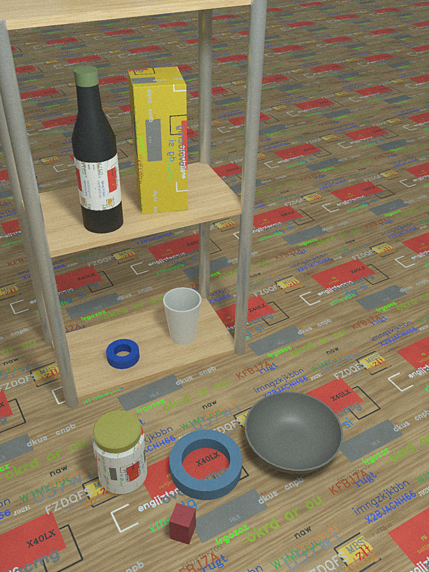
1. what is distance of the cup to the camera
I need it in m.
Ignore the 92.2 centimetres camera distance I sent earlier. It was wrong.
I'd estimate 1.106 meters.
